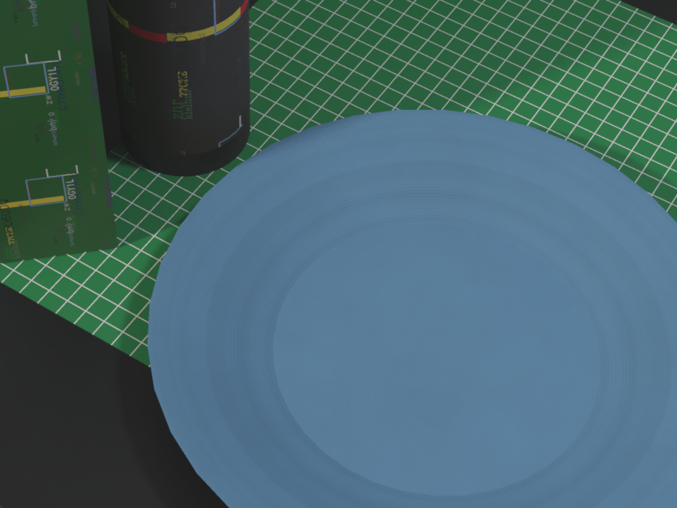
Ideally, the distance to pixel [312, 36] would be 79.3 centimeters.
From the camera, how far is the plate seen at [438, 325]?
63.2 centimeters from the camera.

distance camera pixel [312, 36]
Somewhere near 74.2 centimeters.

